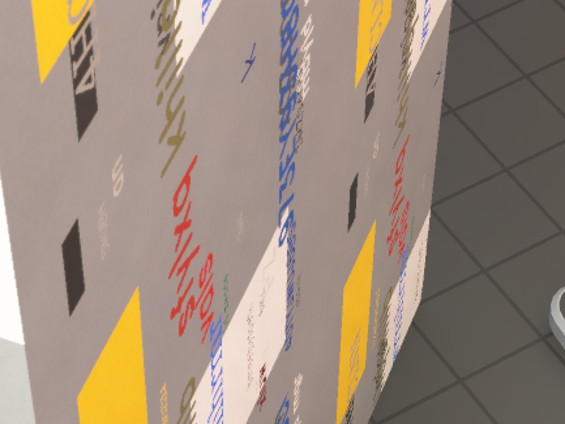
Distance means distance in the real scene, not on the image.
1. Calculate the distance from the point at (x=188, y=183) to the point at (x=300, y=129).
about 6.4cm
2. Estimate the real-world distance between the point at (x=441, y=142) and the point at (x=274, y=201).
about 24.3cm
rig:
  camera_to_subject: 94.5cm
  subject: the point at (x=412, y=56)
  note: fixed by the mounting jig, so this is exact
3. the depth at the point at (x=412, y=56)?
94.5cm
